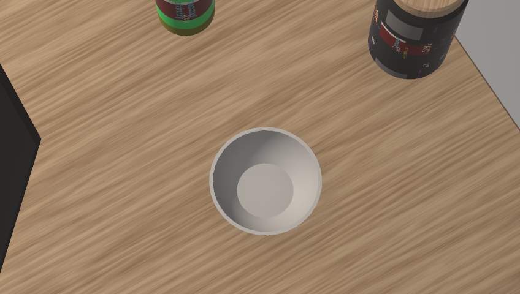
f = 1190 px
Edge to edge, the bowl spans 9 centimeters.
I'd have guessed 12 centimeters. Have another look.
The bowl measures 9 centimeters across.
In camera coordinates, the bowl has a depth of 100 centimeters.
